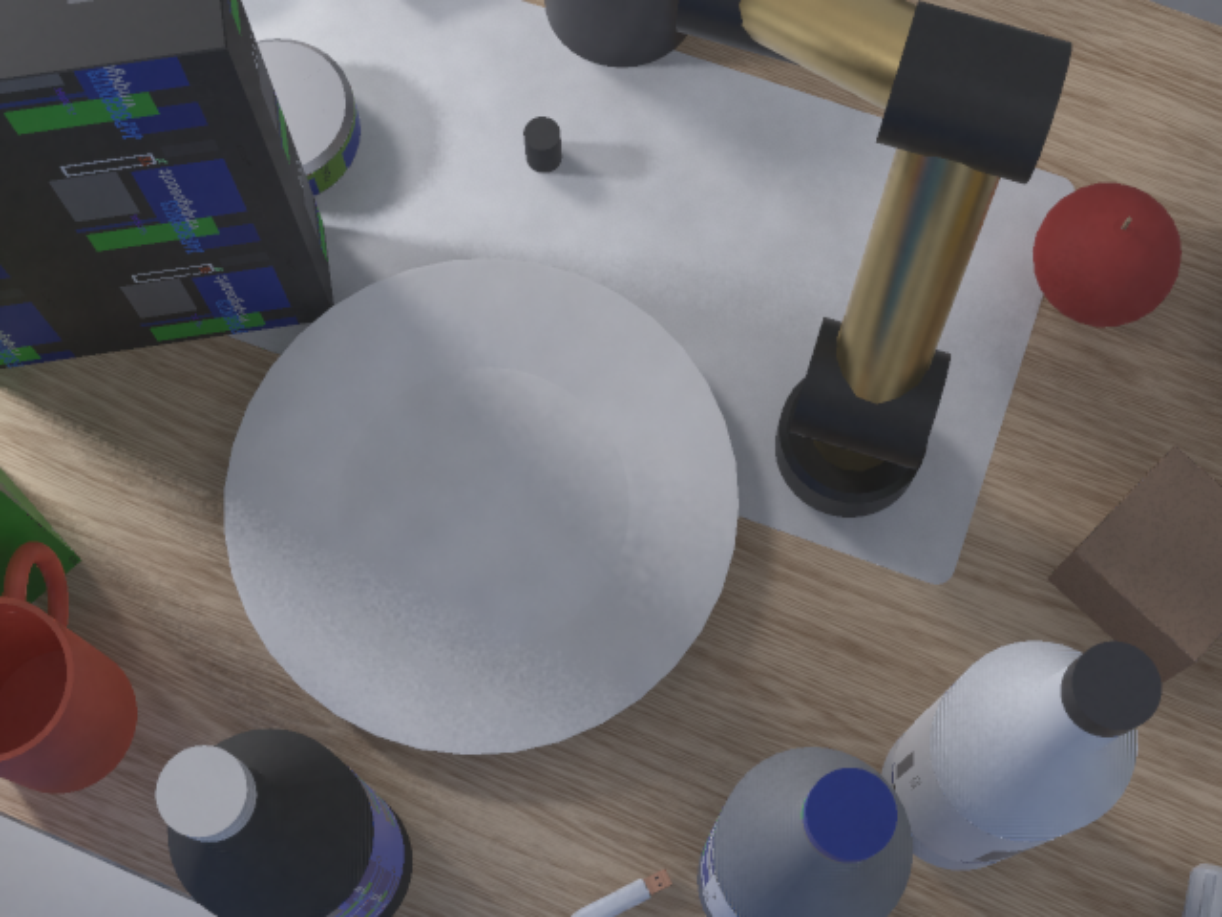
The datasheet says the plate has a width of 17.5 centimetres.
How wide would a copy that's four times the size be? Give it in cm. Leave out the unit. 70
